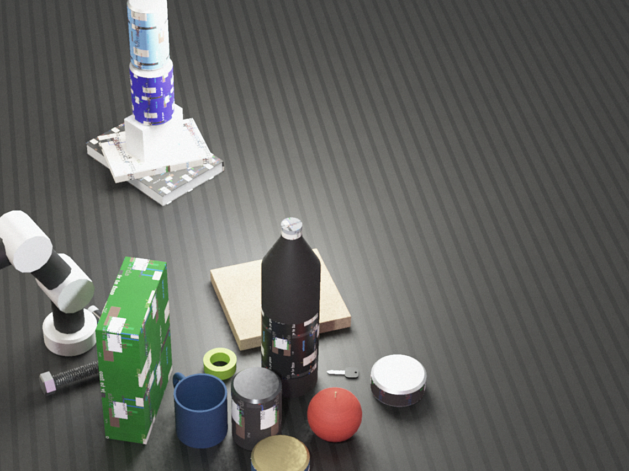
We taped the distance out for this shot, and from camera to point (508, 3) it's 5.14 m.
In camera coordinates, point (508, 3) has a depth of 5.14 m.
